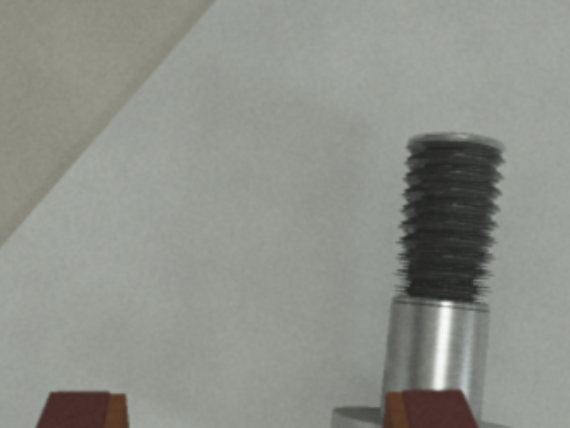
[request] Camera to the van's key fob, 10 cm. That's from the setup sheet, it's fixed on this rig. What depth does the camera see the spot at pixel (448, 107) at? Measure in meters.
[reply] 0.201 m from the camera.
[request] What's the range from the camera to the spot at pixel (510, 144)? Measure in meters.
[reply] Its depth is about 0.201 m.
